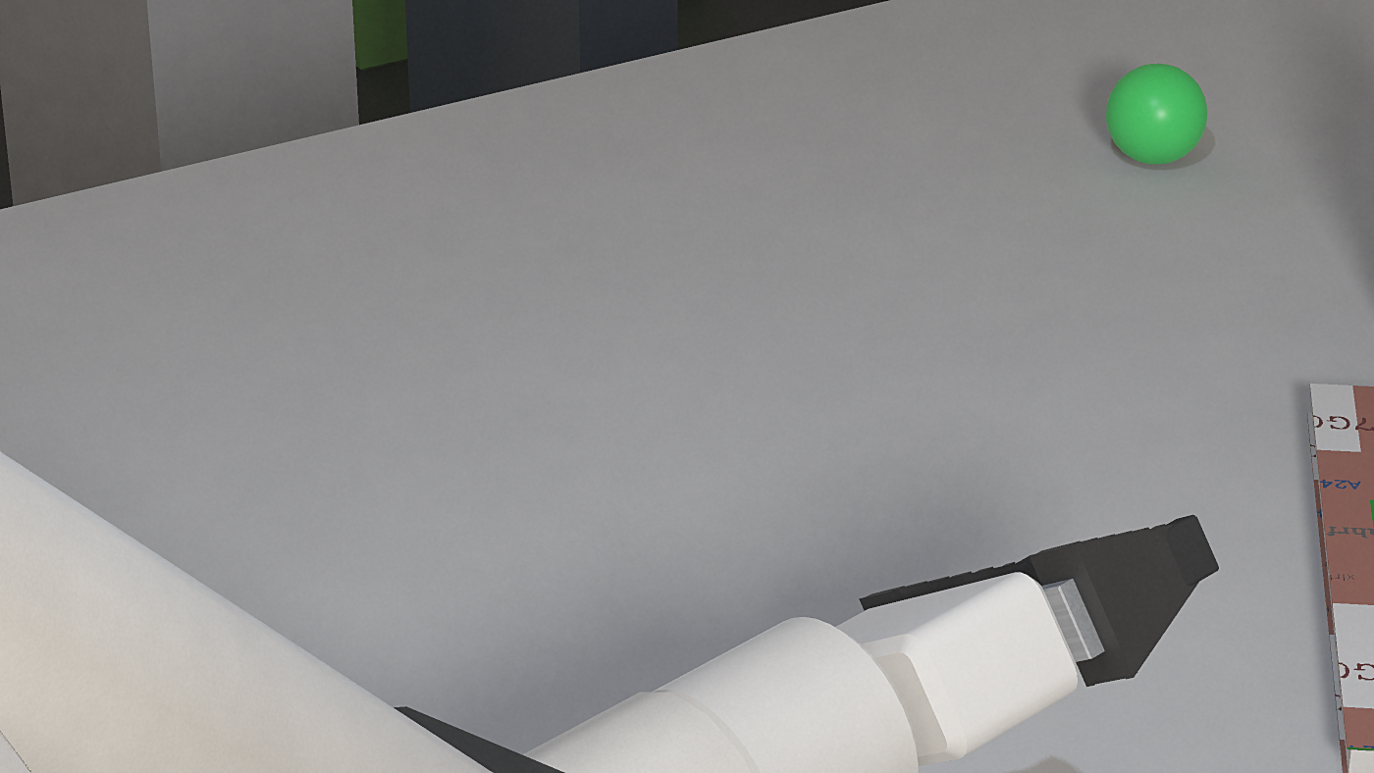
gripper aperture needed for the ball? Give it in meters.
0.04 meters

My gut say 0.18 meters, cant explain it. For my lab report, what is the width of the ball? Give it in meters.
0.04 meters

